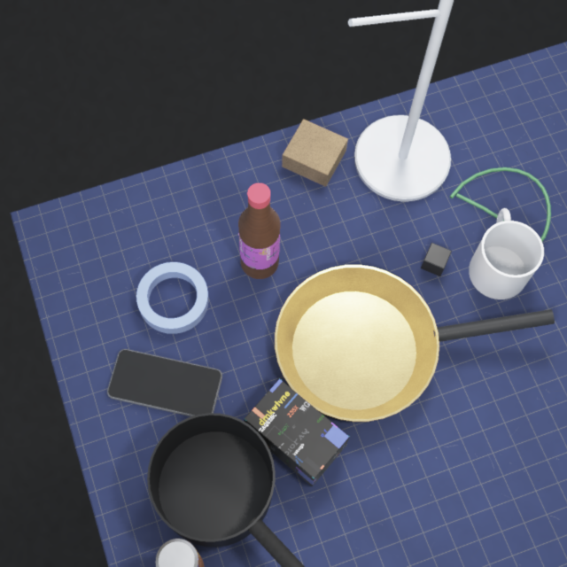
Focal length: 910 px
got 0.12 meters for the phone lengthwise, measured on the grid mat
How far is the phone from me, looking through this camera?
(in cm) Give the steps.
True size ≈ 12.0 cm (given)
Edges: (113, 372), (217, 396)
Size in pixels = √((217 − 113)² + (396 − 372)²) = 107 px
Depth = focal length × true size ÷ size in pixels = 910 × 12.0 ÷ 107 = 102.1 cm
